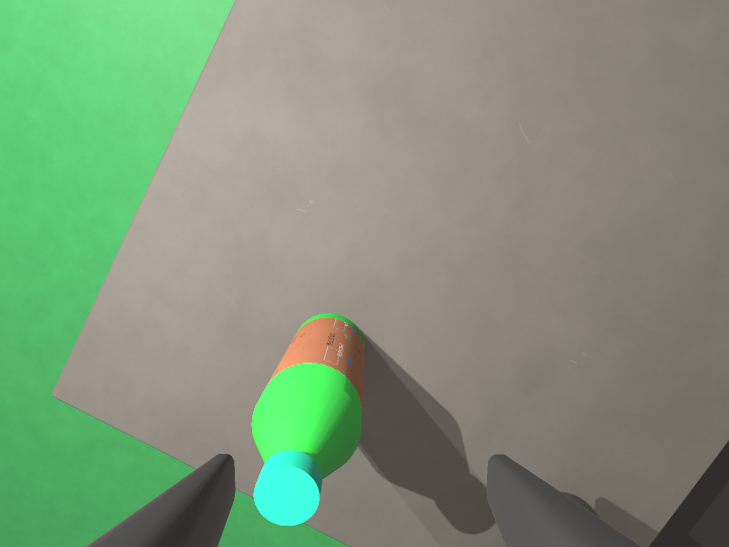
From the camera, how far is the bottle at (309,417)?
That's 0.241m.

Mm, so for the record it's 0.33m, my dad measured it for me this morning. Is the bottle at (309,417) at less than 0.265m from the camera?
no

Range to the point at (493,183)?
That's 0.529m.

